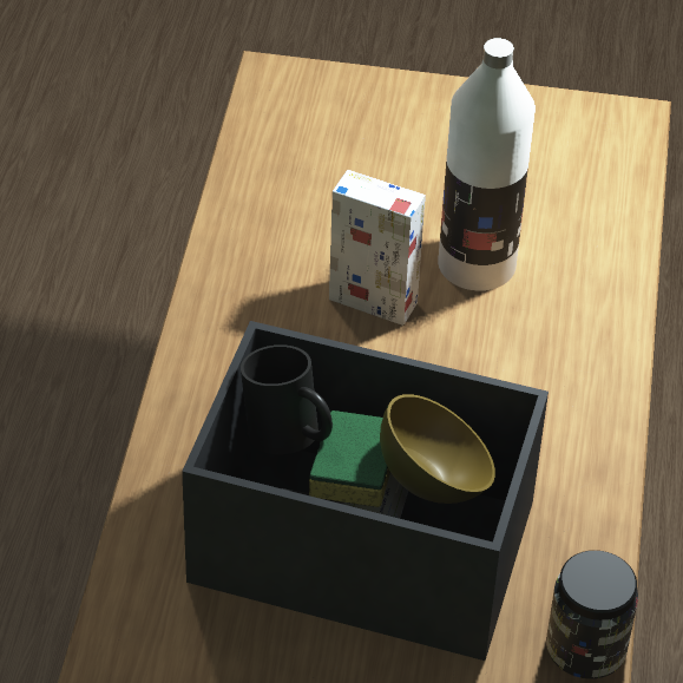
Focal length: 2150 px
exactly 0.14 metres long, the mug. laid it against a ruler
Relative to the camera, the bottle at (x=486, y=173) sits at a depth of 3.02 metres.
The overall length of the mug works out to 0.14 metres.
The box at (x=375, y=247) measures 0.13 metres across.
